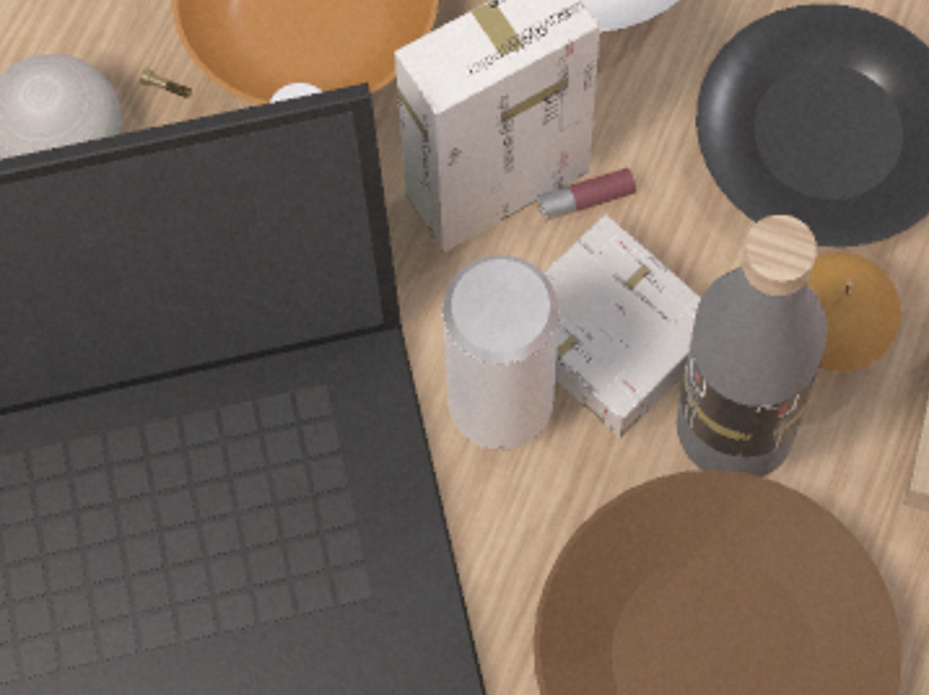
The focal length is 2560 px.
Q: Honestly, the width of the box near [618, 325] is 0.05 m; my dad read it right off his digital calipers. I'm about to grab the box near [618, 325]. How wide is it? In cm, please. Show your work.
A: True size: about 5.0 cm, as given
There's nothing to calculate: the width is 5.0 cm.
